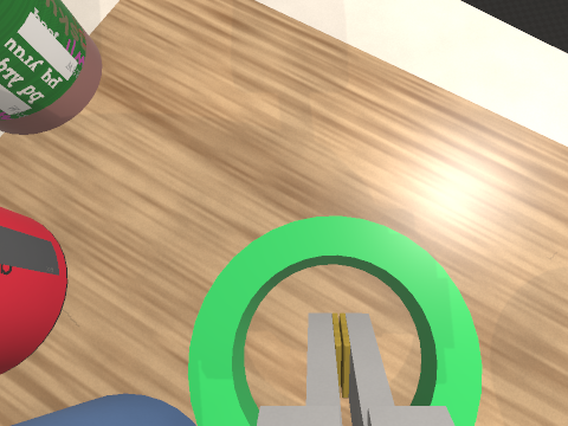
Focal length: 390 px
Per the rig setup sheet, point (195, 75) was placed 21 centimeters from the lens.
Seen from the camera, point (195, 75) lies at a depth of 21 centimeters.
